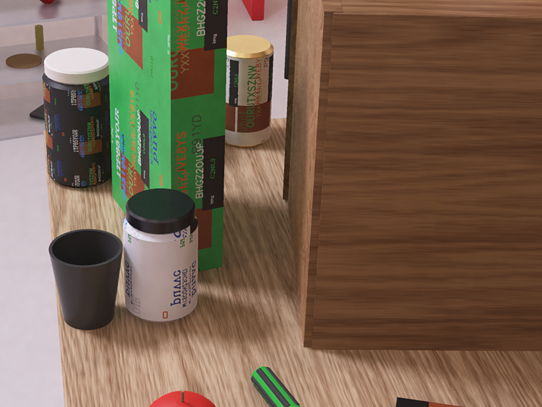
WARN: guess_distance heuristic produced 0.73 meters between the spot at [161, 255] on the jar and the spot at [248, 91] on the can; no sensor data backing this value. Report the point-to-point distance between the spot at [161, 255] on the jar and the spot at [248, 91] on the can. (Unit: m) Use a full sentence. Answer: The distance from the spot at [161, 255] on the jar to the spot at [248, 91] on the can is 0.38 meters.
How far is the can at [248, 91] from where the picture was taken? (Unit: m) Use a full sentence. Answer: Relative to the camera, the can at [248, 91] sits at a depth of 1.433 meters.
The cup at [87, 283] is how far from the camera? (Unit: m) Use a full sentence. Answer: Relative to the camera, the cup at [87, 283] sits at a depth of 1.1 meters.
